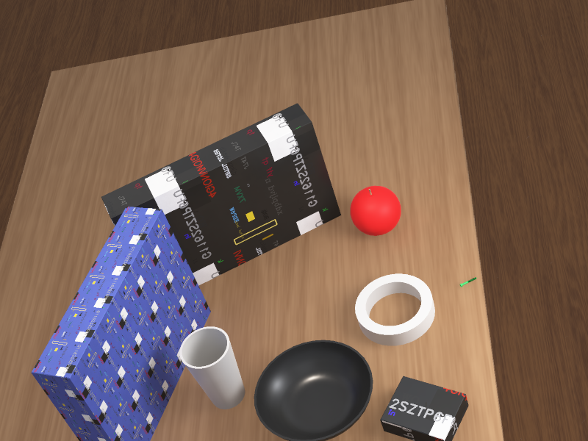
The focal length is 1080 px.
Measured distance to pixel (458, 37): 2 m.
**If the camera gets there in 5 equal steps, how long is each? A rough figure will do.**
It works out to 0.4 m.

